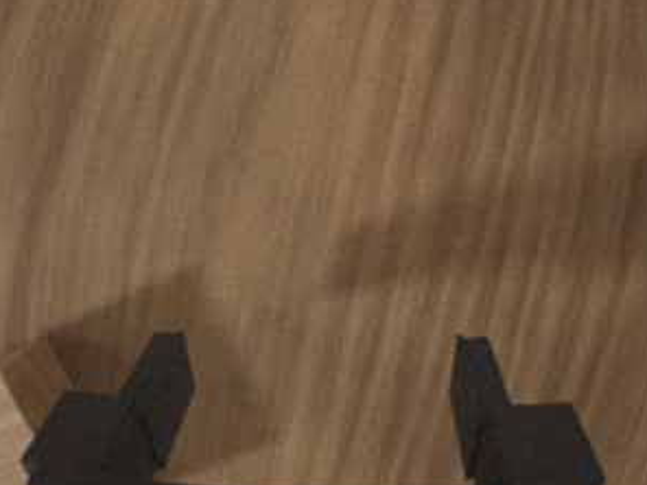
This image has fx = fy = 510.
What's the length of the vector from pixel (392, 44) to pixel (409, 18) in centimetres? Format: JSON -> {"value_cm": 1.1}
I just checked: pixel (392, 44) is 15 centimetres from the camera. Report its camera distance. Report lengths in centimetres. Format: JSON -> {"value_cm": 15}
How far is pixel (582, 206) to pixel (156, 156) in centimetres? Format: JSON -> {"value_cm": 14.3}
